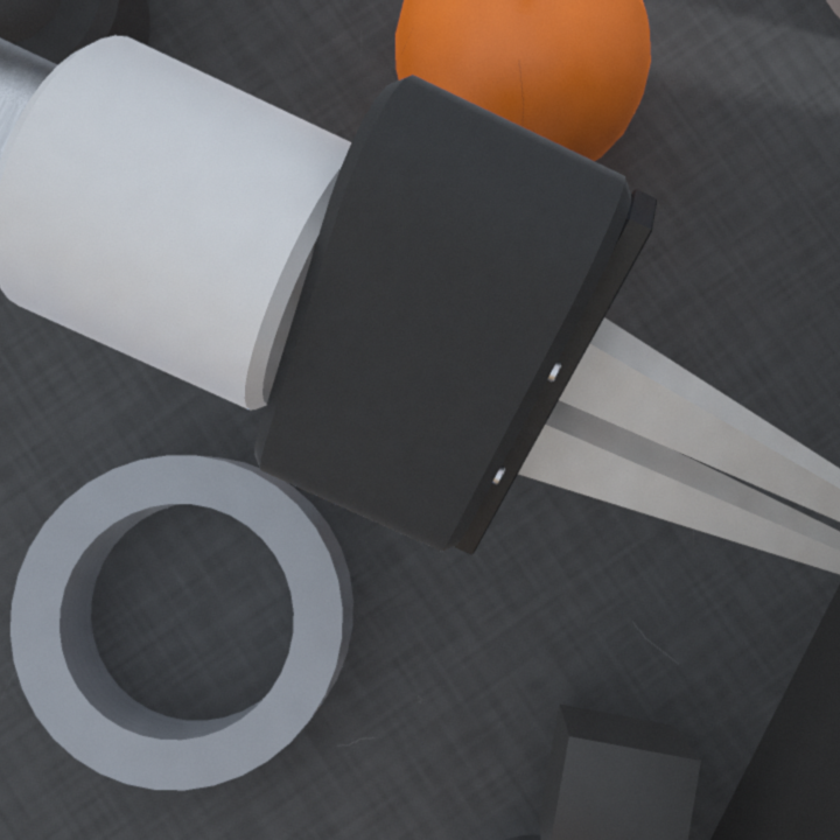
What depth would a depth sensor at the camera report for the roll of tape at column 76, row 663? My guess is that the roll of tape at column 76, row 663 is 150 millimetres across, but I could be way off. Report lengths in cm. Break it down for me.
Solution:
Actual size ≈ 11.0 cm
Edge pixels: (11, 622), (351, 622)
Apparent size = 351 - 11 = 340 px
Focal length ≈ 930 px
Distance = focal length · actual size / apparent size = 930 · 11.0 / 340 = 30.1 cm
